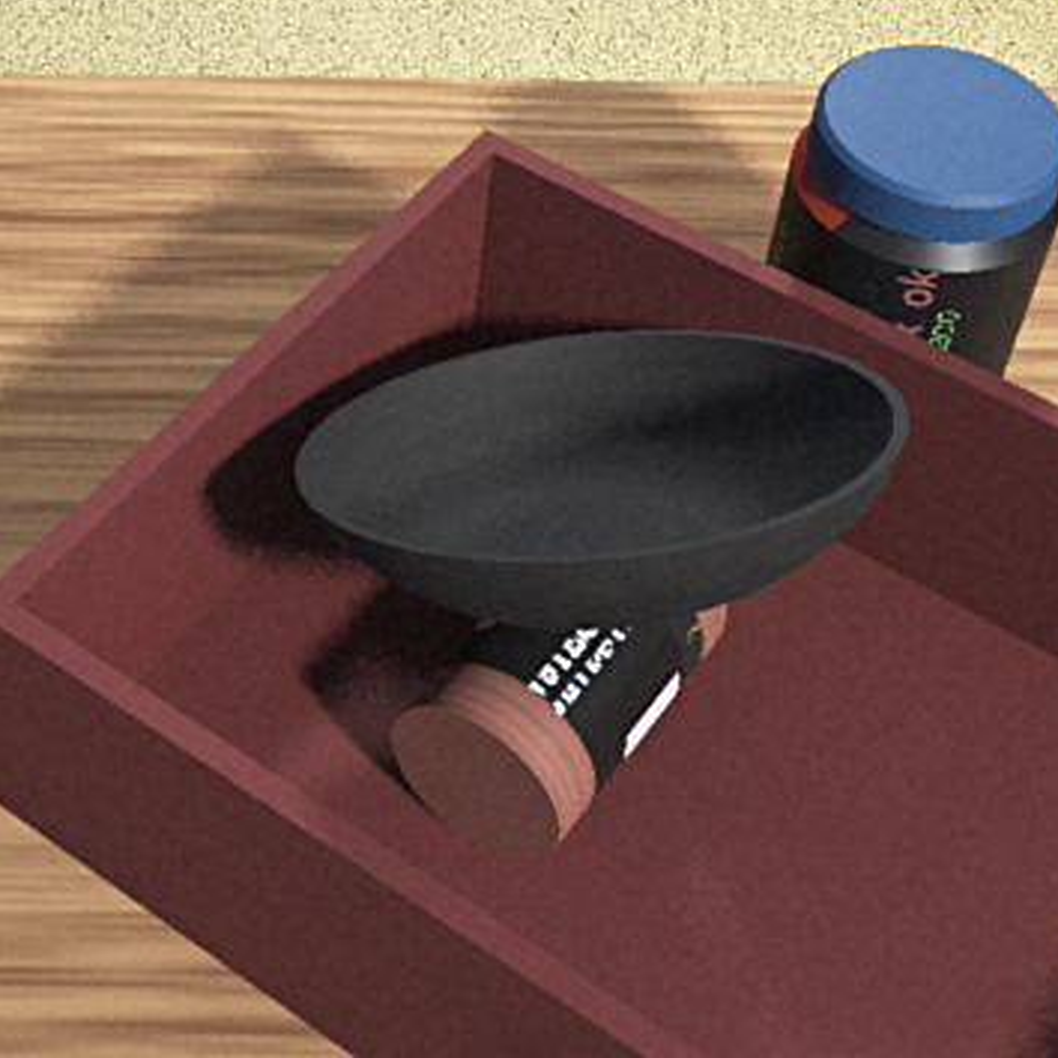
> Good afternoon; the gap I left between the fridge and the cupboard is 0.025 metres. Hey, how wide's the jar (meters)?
About 0.066 metres.
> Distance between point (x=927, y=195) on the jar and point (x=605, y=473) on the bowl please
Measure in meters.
About 0.1 metres.
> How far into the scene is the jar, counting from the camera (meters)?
About 0.534 metres.
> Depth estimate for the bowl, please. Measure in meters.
About 0.548 metres.
